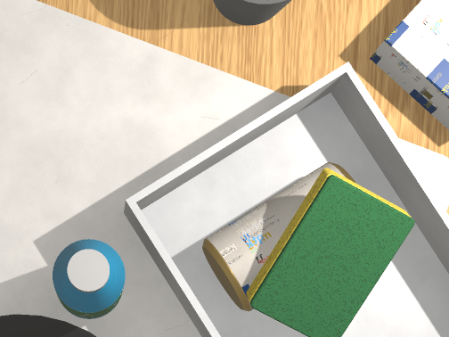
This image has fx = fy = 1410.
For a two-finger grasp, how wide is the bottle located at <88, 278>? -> Around 52mm across.
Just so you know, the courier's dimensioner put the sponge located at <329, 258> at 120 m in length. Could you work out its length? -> It looks closer to 117mm, so I'd double-check that 120 m.
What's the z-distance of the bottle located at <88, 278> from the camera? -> I'd say 993mm.
